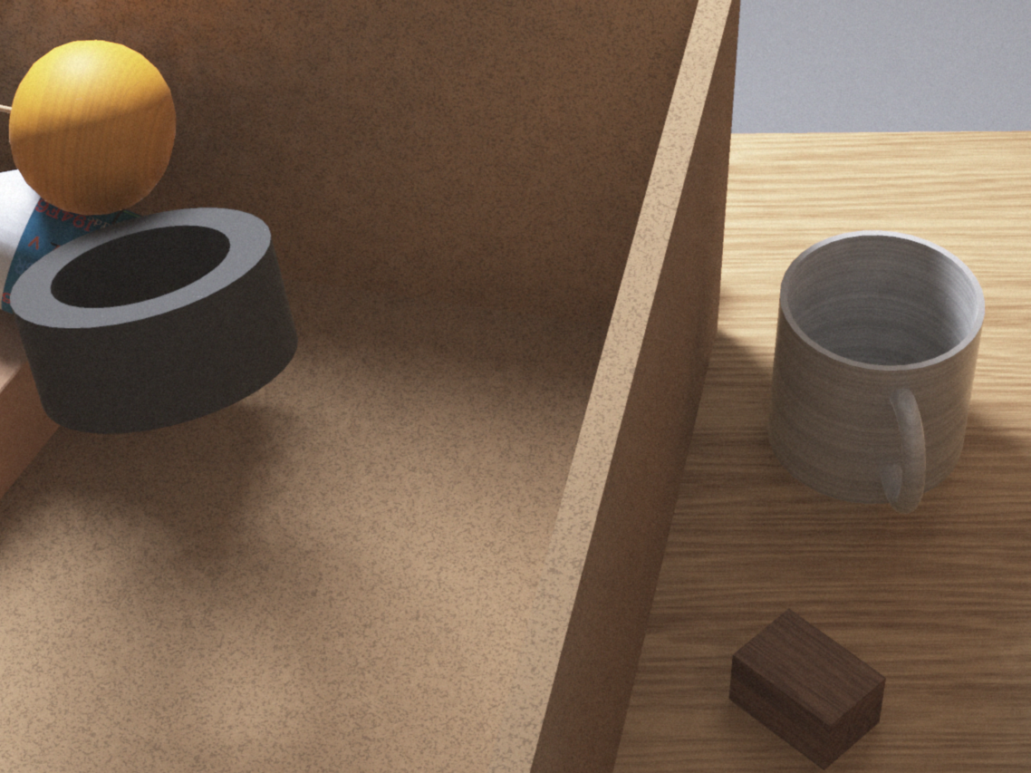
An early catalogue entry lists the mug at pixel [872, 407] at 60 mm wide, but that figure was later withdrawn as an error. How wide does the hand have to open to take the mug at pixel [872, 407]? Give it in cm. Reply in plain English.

About 8.7 centimetres.

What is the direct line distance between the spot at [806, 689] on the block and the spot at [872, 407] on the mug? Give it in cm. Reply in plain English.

The distance is about 13.8 centimetres.

